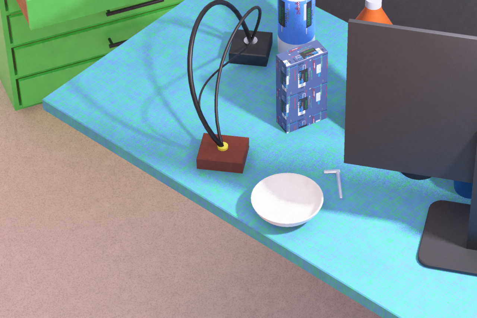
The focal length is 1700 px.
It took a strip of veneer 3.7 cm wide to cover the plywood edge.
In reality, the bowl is 13 cm wide.
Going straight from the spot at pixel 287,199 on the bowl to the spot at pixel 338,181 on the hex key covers 11 cm.
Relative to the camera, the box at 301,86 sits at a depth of 323 cm.
